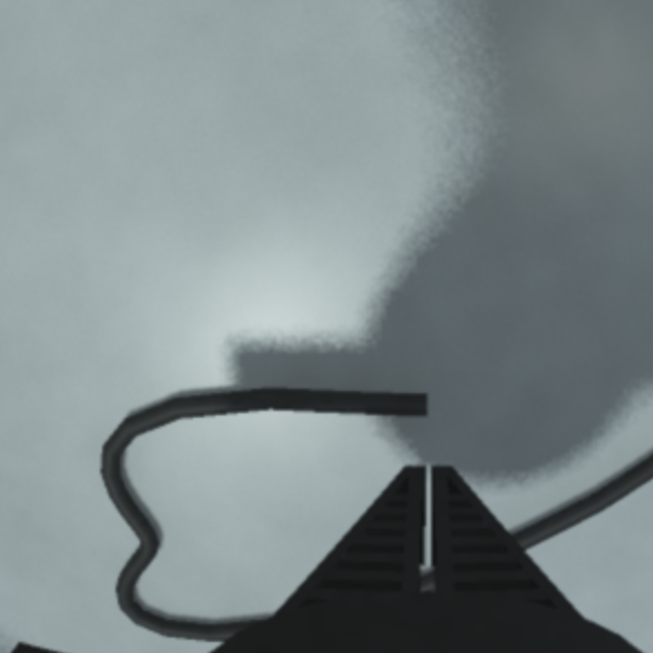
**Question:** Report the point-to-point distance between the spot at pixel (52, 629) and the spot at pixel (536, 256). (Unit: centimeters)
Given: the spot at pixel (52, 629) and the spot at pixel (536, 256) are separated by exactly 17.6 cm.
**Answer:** No need to estimate: it's 17.6 cm.

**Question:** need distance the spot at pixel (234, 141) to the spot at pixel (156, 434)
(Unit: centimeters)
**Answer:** I get 7 cm.

